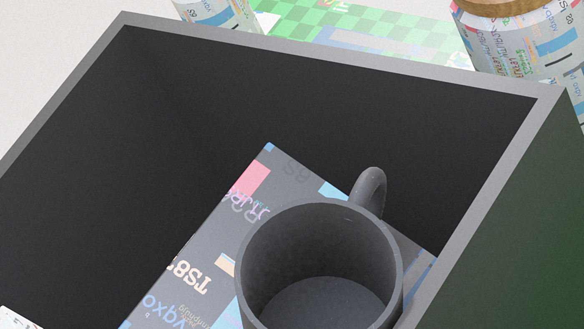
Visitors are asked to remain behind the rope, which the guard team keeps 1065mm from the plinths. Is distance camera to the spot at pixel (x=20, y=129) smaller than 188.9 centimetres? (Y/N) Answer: N
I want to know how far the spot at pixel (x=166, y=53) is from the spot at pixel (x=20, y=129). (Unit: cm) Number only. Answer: 154.2
